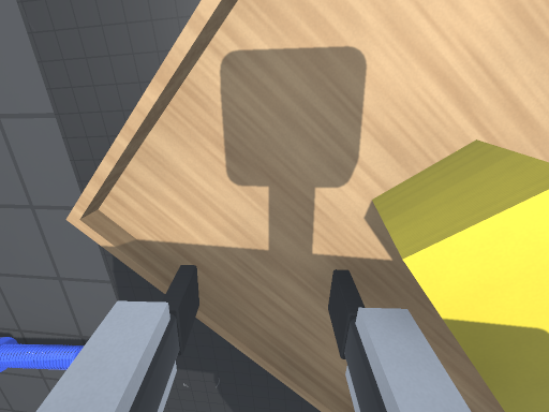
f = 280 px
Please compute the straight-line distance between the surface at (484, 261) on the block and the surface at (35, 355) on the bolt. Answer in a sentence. A straight line from the surface at (484, 261) on the block to the surface at (35, 355) on the bolt would be 20.5 cm long.
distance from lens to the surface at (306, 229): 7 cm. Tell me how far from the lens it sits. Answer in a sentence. The camera is separated from the surface at (306, 229) by 7 cm.
